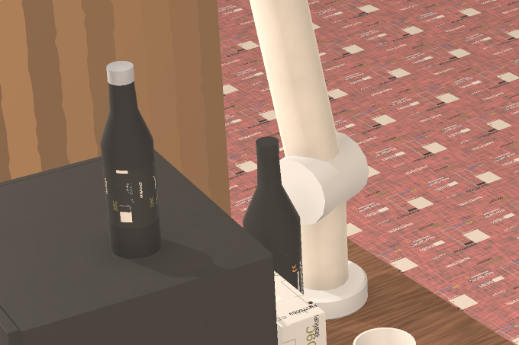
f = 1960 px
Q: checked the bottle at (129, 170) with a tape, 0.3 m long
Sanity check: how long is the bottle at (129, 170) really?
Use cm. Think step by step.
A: Physical span ≈ 30.0 cm (given)
No estimate is needed, so the answer is 30.0 cm.
